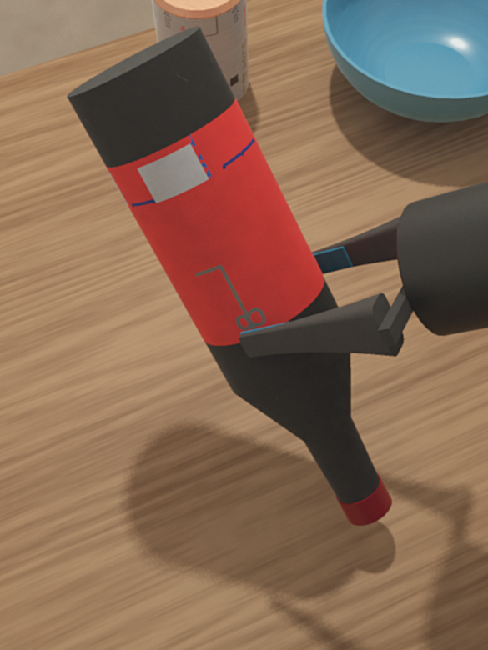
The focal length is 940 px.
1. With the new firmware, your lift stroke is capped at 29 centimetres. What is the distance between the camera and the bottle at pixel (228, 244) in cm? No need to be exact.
roughly 47 centimetres
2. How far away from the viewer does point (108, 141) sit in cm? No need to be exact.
roughly 46 centimetres
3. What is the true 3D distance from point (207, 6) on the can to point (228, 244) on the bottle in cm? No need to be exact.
roughly 30 centimetres
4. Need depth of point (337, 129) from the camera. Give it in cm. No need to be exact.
roughly 78 centimetres
